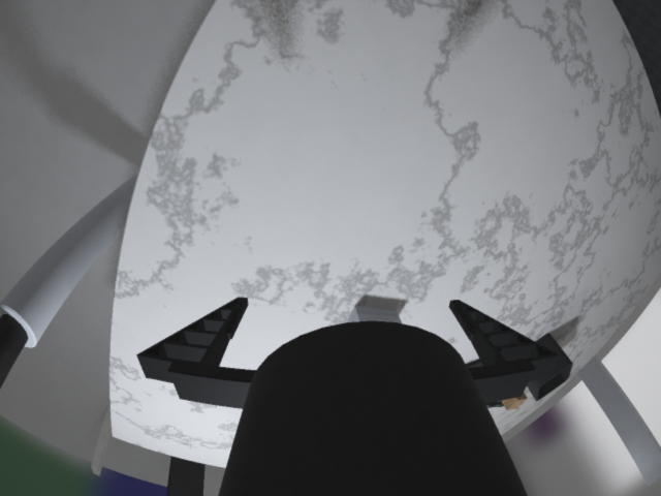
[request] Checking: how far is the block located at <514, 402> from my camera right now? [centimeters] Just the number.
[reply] 53.3
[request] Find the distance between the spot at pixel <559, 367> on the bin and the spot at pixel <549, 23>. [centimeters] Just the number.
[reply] 53.6
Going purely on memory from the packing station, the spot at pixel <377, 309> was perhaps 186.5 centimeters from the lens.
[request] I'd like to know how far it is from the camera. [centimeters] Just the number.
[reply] 34.7
